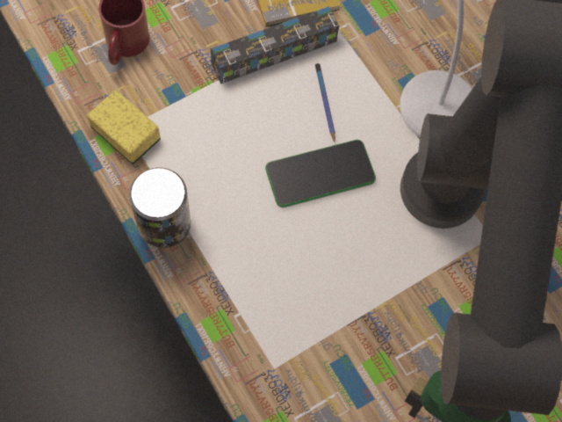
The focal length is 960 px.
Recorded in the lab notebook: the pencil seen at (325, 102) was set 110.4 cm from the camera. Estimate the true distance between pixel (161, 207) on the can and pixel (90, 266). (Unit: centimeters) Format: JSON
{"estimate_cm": 76.1}
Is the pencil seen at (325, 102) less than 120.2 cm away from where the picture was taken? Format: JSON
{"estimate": true}
